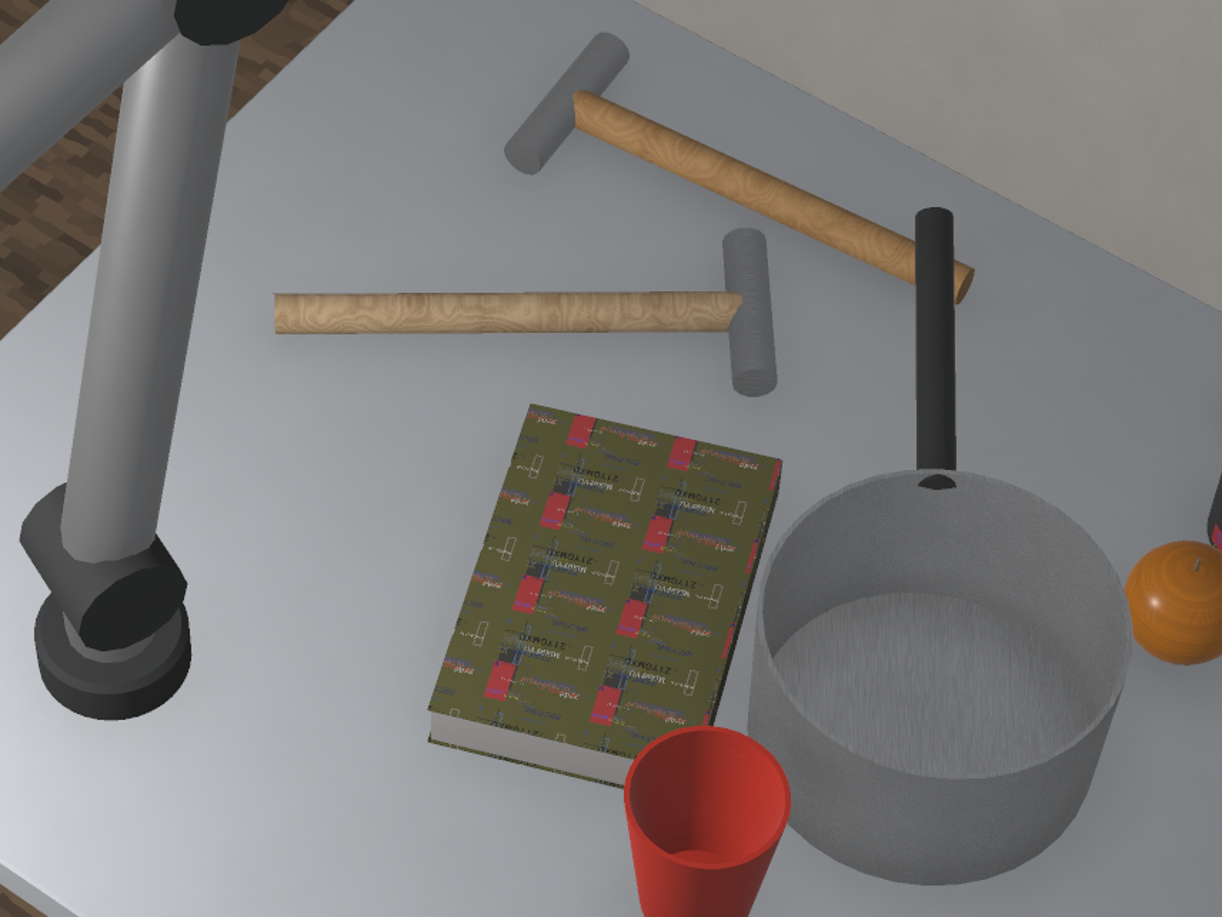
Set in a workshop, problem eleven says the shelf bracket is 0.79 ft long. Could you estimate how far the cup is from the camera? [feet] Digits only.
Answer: 6
